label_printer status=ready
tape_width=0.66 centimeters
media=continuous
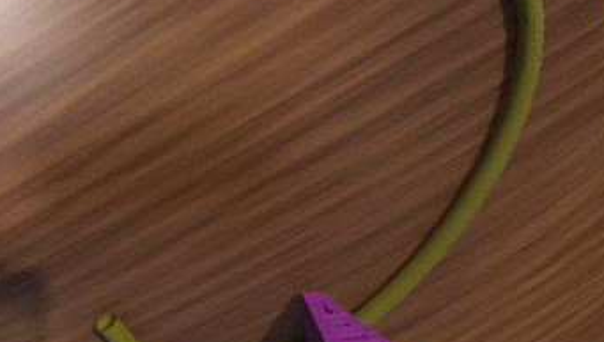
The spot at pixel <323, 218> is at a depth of 12.6 centimeters.
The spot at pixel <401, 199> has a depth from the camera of 12.8 centimeters.
